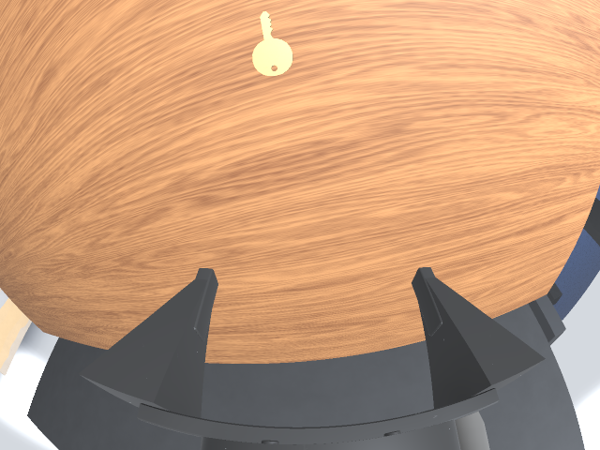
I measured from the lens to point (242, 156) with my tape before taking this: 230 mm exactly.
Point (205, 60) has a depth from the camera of 173 mm.
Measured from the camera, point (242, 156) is 230 mm away.
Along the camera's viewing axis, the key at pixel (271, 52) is 168 mm out.
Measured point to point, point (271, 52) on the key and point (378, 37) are 92 mm apart.
